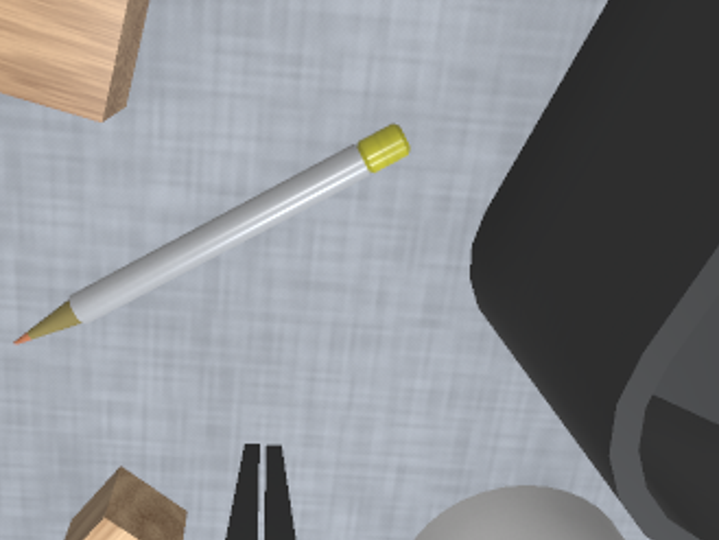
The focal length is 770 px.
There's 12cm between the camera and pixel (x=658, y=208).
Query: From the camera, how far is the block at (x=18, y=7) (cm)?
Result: Around 13.2cm.
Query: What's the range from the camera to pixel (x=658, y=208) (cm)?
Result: 12cm.
